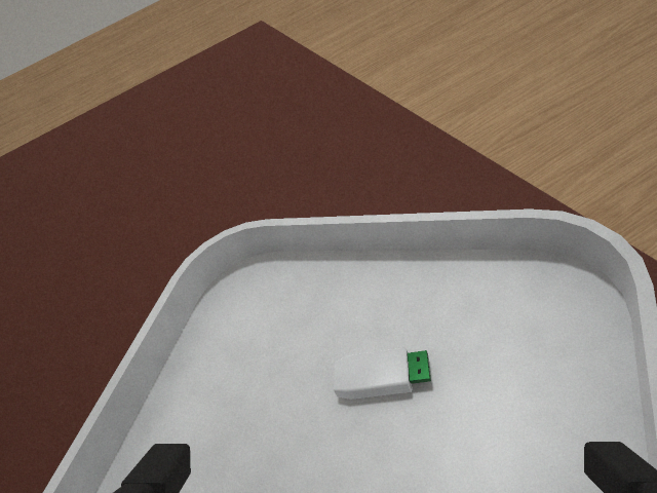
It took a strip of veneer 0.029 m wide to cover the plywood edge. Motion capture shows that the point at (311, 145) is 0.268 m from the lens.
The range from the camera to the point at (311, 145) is 0.268 m.
